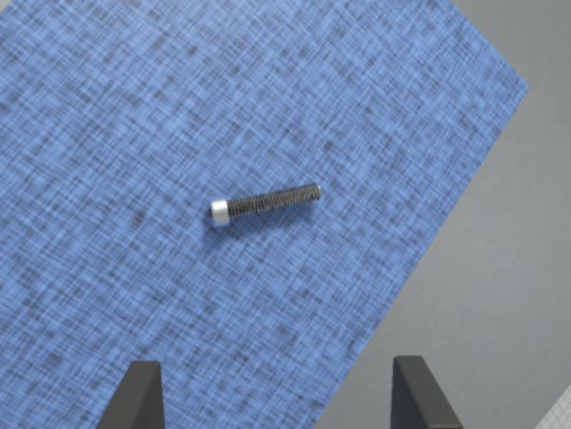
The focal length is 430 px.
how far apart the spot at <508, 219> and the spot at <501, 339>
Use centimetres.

About 9.3 cm.

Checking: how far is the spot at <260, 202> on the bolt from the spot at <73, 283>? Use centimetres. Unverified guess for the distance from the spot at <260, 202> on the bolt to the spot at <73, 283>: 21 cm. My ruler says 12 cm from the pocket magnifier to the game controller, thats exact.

About 11.6 cm.

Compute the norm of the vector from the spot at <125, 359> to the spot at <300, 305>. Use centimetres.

About 11.2 cm.

